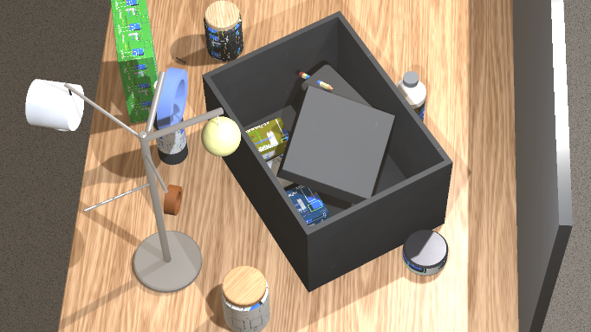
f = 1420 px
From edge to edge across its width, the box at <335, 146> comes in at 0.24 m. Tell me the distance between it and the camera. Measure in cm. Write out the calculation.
True span ≈ 24.0 cm (given)
Opposite edges: (291, 131), (381, 161)
Span in the image = √((381 − 291)² + (161 − 131)²) = 95 px
Depth = focal length × true span ÷ span in the image = 1420 × 24.0 ÷ 95 = 358.7 cm
